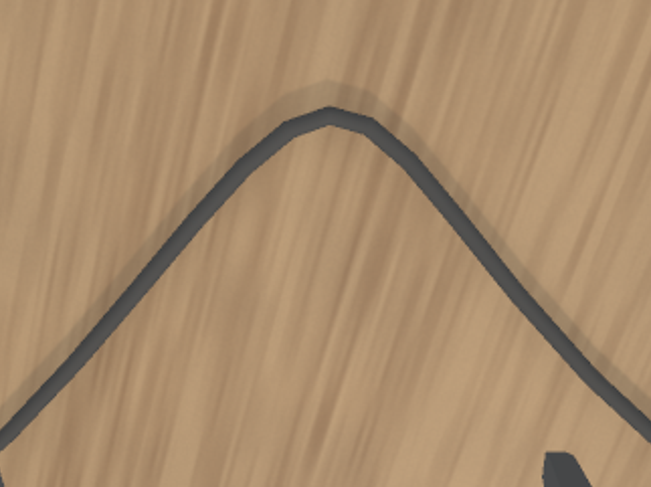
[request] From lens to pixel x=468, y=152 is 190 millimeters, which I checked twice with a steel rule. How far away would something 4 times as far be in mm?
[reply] 760 millimeters
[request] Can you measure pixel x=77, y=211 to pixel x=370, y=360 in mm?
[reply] About 89 millimeters
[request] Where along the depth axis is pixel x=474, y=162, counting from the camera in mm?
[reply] About 190 millimeters
